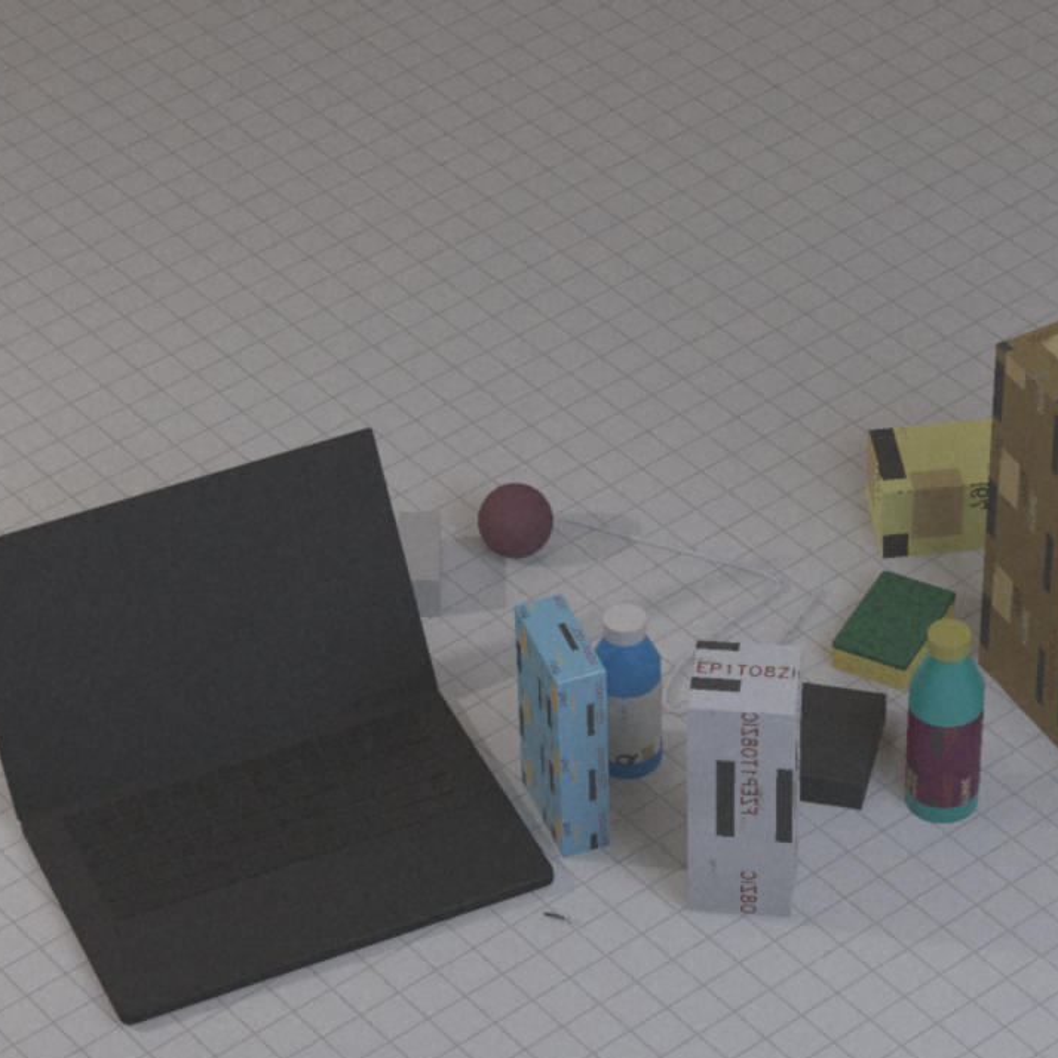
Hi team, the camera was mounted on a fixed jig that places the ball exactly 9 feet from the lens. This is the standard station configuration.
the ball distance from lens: 9 feet.
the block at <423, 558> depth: 9 feet.
